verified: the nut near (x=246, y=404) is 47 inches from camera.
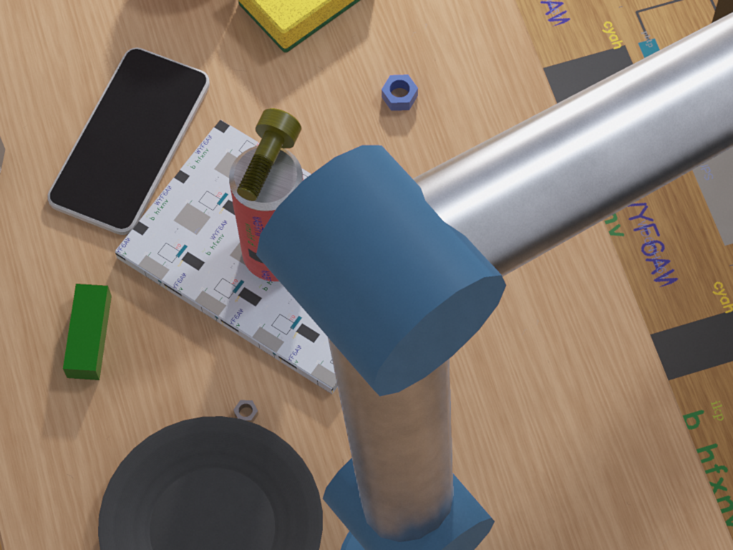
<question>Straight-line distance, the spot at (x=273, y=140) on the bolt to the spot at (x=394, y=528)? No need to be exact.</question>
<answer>11 inches</answer>
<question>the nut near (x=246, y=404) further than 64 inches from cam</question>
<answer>No</answer>
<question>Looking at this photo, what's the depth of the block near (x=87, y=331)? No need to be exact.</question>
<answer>47 inches</answer>
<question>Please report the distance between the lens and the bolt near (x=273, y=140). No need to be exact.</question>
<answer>44 inches</answer>
